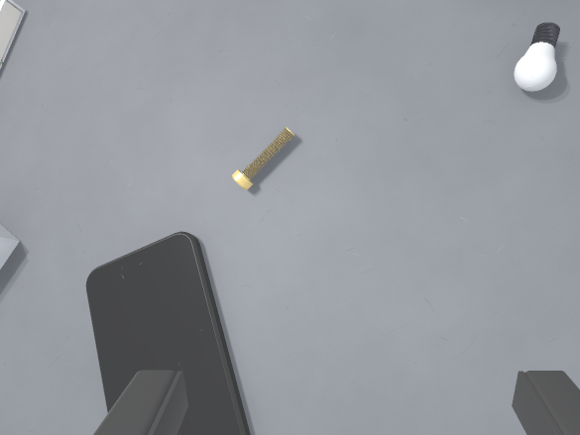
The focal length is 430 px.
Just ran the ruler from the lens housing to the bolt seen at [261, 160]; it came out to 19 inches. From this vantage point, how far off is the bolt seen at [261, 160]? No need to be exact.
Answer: 19 inches.
